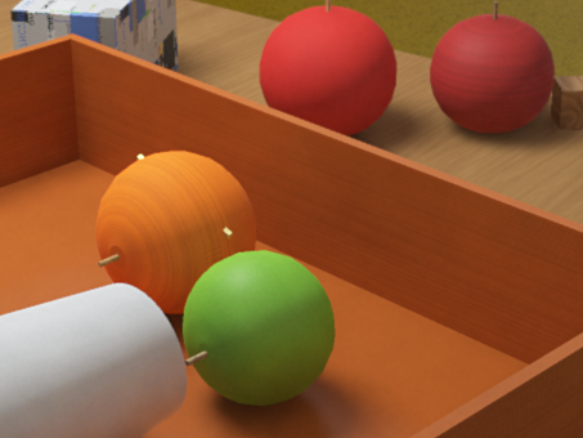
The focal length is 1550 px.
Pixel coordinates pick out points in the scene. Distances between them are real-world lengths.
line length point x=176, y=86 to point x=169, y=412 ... 0.25 m.
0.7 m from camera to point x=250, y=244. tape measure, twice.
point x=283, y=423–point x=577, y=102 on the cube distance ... 0.36 m.
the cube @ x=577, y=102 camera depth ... 0.92 m.
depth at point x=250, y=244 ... 0.7 m.
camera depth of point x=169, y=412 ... 0.6 m.
